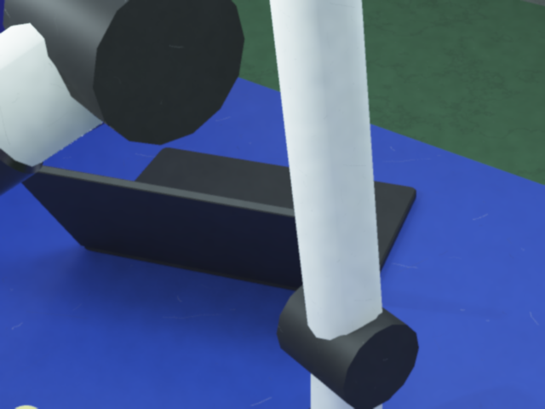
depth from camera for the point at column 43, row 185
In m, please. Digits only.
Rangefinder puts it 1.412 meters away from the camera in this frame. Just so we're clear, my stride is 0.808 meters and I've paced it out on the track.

1.412

